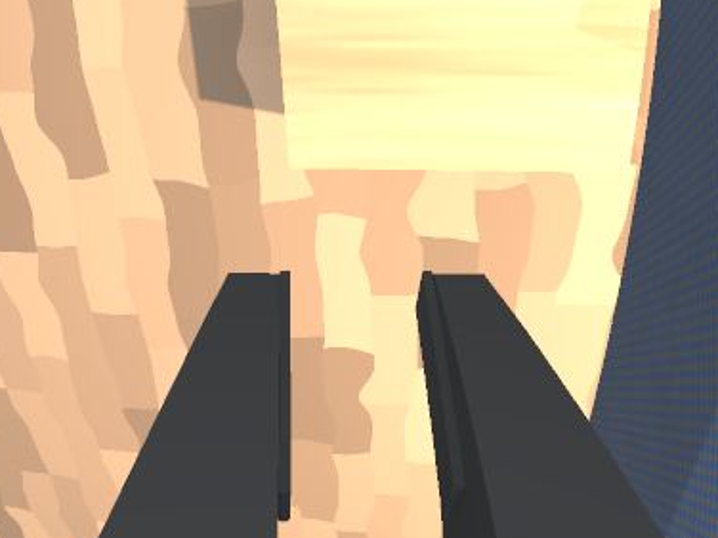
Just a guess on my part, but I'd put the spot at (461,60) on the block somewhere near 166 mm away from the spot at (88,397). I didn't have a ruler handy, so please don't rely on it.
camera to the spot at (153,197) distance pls 222 mm or so.
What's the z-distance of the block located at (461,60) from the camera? The depth is 166 mm.
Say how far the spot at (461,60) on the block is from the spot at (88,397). My estimate is 185 mm.
